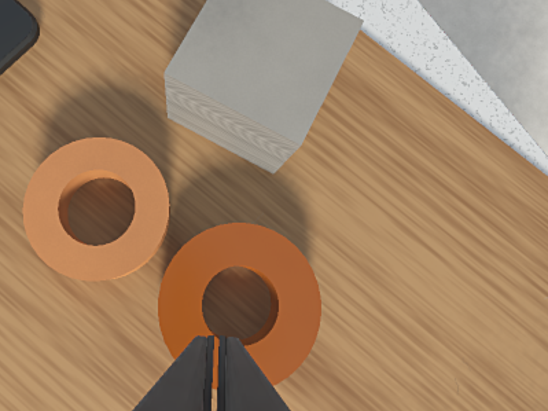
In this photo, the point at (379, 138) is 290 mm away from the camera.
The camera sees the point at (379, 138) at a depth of 290 mm.
